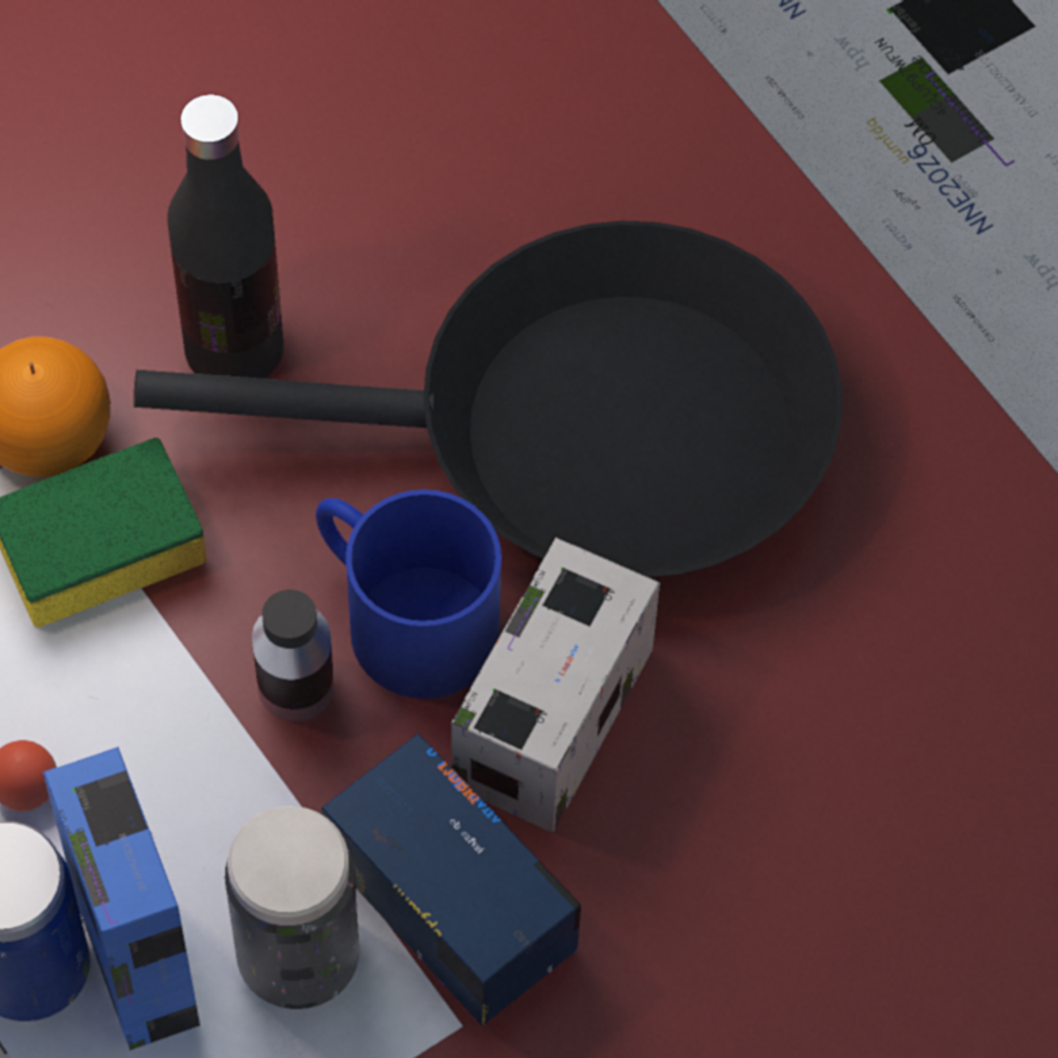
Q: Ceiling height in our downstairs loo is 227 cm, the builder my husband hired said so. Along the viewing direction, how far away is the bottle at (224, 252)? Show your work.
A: Real size ≈ 5.9 cm
Edge pixels: (170, 243), (274, 234)
Apparent size = √((274 - 170)² + (243 - 234)²) = 104 px
Focal length ≈ 3430 px
Distance = focal length · real size / apparent size = 3430 · 5.9 / 104 = 194.6 cm
